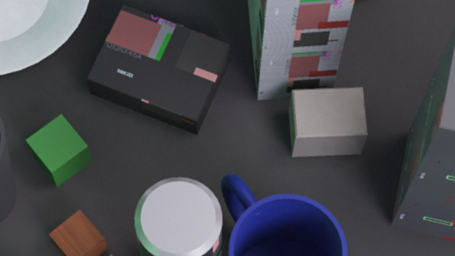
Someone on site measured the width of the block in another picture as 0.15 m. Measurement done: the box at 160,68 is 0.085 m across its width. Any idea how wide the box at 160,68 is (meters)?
From what you told me, 0.085 m.
